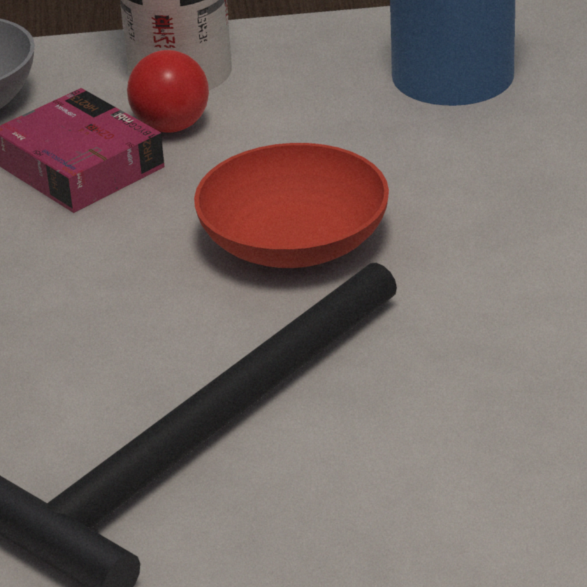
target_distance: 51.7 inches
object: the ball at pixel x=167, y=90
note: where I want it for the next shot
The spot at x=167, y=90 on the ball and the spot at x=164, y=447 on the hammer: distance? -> 13.7 inches
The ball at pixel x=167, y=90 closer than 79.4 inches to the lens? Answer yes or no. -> Yes
